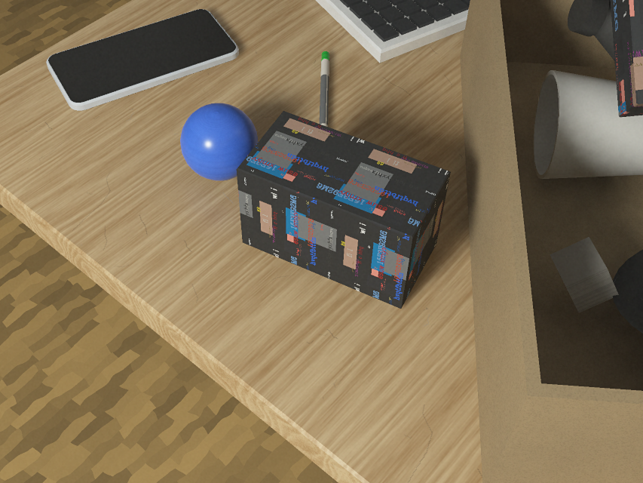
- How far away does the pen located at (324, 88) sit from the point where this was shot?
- roughly 69.3 cm
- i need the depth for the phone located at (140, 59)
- roughly 71 cm
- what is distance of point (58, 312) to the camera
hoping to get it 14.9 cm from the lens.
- roughly 160 cm
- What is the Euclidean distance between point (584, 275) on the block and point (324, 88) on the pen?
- roughly 27.9 cm
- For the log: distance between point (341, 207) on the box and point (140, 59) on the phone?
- roughly 28.5 cm
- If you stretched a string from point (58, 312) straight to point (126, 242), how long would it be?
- roughly 107.6 cm
